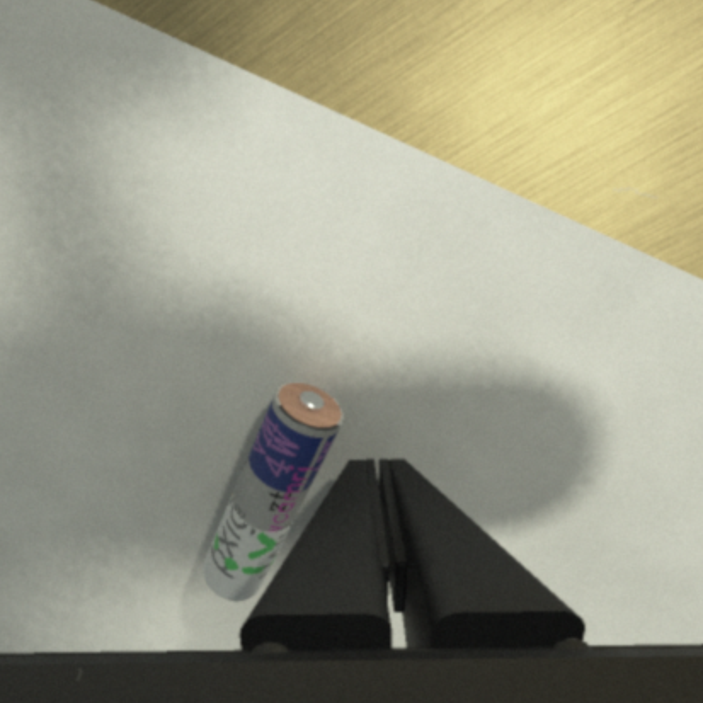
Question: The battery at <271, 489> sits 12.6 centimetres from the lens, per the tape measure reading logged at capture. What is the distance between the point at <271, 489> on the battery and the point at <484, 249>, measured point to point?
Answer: 7.6 centimetres.

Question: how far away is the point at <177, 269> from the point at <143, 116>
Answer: 3.4 centimetres.

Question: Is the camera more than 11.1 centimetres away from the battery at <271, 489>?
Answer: Yes.

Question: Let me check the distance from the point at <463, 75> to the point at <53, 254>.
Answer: 10 centimetres.

